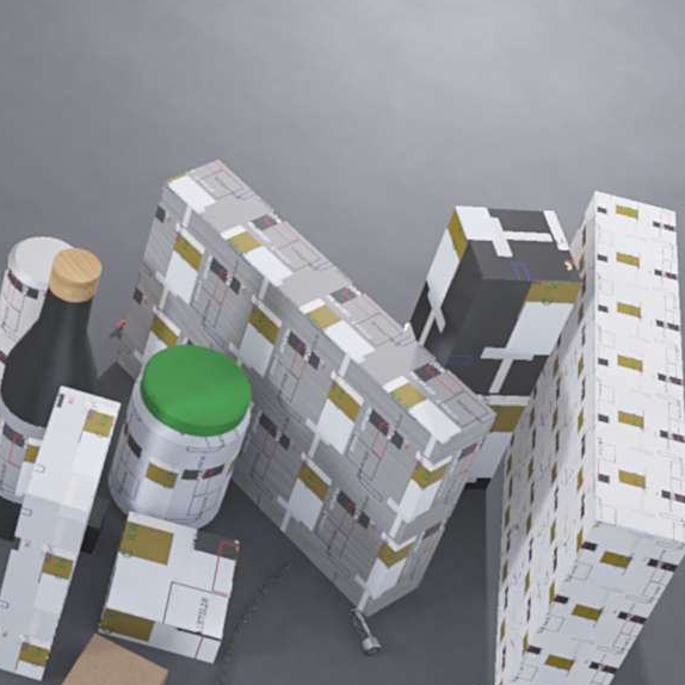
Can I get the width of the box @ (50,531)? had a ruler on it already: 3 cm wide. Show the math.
True span = 3.0 cm (given)
Answer: 3.0 cm
